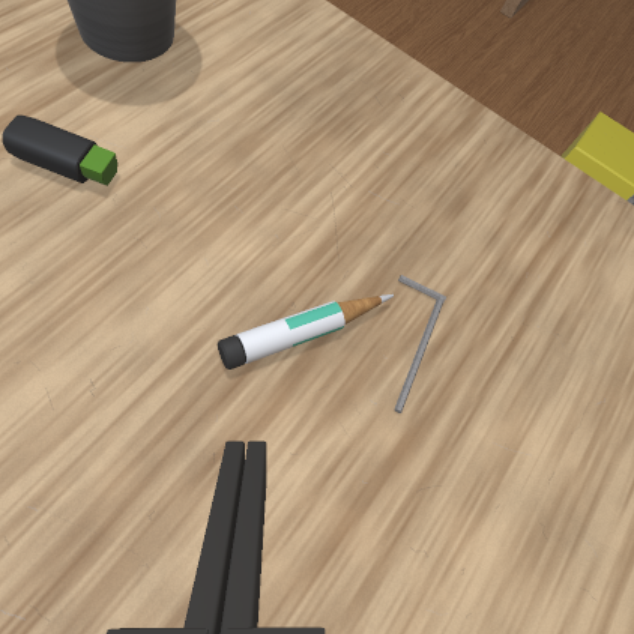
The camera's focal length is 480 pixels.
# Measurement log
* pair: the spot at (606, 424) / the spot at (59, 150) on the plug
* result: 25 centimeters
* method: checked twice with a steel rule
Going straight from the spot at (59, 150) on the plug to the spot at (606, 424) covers 25 centimeters.
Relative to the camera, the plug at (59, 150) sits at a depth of 19 centimeters.
